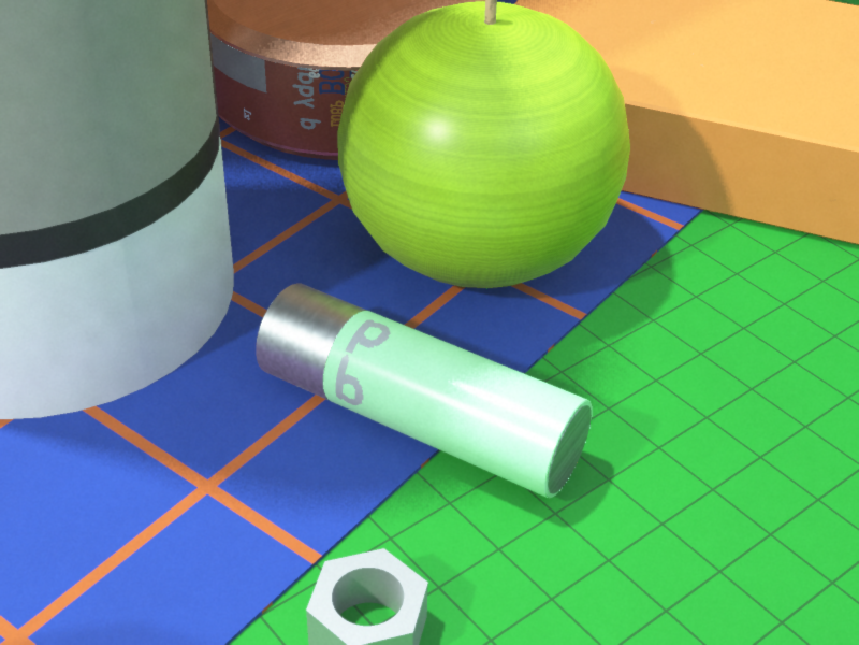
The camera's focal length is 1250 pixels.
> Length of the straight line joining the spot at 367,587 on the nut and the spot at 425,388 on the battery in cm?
4.2 cm
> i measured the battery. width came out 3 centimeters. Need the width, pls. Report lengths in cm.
3 cm
